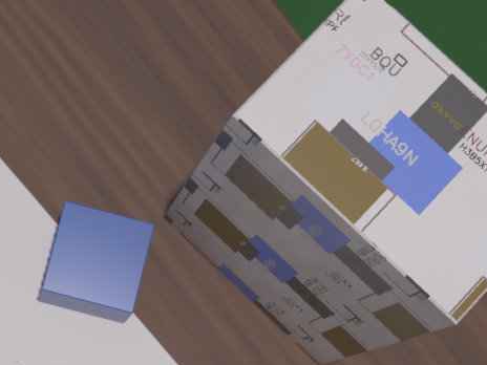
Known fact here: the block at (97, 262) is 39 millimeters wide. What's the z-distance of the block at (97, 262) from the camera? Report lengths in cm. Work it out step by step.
True size ~ 3.9 cm (given)
Opposite edges: (51, 250), (141, 274)
Apparent size = sqrt((141 - 51)**2 + (274 - 250)**2) = 93 px
Focal length ~ 1250 px
Depth = focal length * true size / apparent size = 1250 * 3.9 / 93 = 52.4 cm
